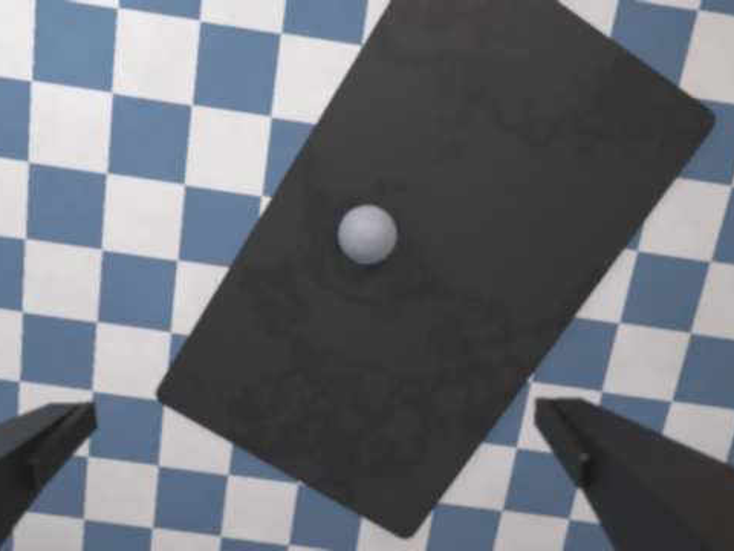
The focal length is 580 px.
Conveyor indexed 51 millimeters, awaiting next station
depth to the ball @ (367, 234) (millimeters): 413
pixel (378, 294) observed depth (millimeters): 467
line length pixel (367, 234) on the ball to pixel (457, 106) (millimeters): 122
